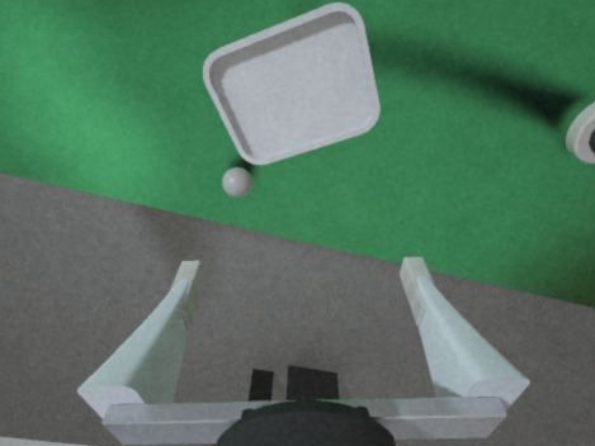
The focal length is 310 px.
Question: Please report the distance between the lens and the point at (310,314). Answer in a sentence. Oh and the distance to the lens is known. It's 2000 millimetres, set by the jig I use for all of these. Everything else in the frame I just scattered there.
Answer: The range from the camera to the point at (310,314) is 2000 millimetres.

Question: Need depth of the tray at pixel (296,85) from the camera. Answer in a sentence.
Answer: The camera is separated from the tray at pixel (296,85) by 362 millimetres.

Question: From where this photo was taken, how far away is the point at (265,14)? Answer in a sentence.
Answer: Along the camera's viewing axis, the point at (265,14) is 324 millimetres out.

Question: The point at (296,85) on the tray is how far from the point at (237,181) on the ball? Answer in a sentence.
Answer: The distance from the point at (237,181) on the ball to the point at (296,85) on the tray is 136 millimetres.

